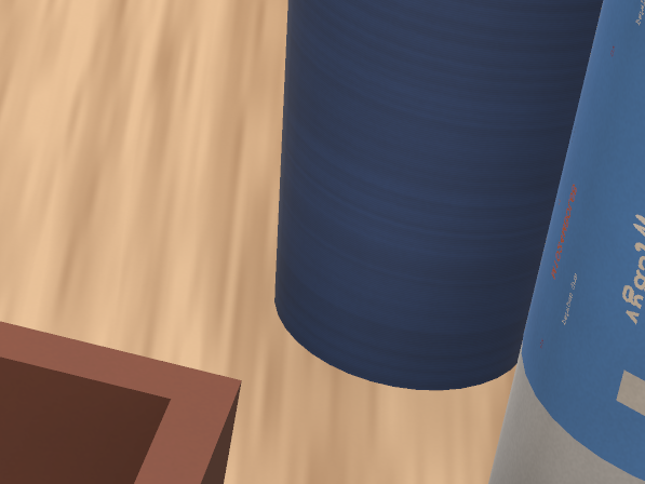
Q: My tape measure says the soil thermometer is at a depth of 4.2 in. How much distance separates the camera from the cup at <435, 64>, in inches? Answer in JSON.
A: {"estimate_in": 19.6}
